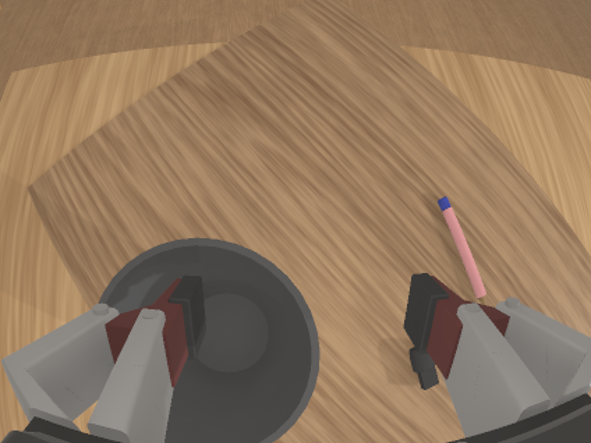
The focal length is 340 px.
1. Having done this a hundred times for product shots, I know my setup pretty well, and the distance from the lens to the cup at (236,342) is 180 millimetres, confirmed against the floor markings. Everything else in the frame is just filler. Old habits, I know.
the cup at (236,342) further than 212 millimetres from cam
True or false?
False
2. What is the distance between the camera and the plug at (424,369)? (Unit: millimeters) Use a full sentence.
The plug at (424,369) sits 176 millimetres from the camera.
